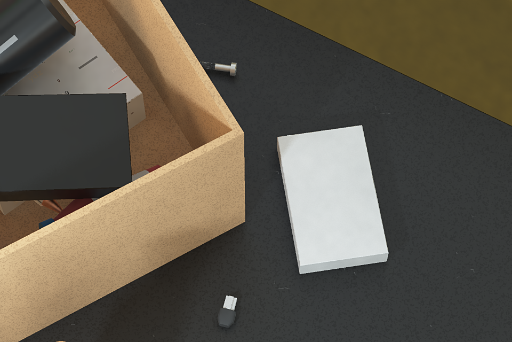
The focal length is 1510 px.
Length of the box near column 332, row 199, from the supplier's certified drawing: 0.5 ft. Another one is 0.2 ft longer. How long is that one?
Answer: That comes to 0.7 ft.
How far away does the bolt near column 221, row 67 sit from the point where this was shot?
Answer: That's 5.5 ft.
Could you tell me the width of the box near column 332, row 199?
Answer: 0.3 ft
